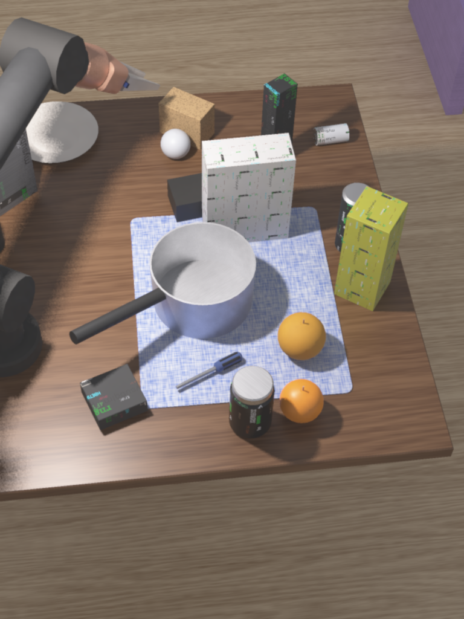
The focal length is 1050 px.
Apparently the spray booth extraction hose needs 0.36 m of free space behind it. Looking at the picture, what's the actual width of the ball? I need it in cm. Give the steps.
Depth ≈ 191.5 cm
Edges: (161, 143), (190, 143)
Span in the image = 190 - 161 = 29 px
Actual span = depth * span in the image / focal length = 191.5 * 29 / 1050 = 5.3 cm
